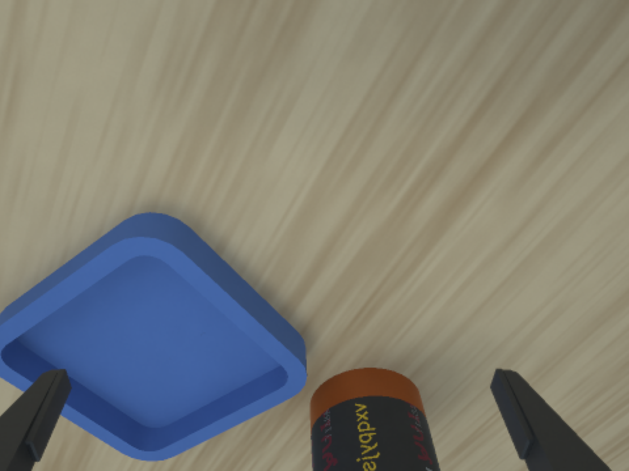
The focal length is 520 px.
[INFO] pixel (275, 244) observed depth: 0.187 meters.
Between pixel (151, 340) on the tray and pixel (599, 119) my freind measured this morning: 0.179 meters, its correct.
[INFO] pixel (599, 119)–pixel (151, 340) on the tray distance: 0.179 meters.
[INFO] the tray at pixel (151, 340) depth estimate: 0.208 meters.
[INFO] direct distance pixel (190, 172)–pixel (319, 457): 0.123 meters.
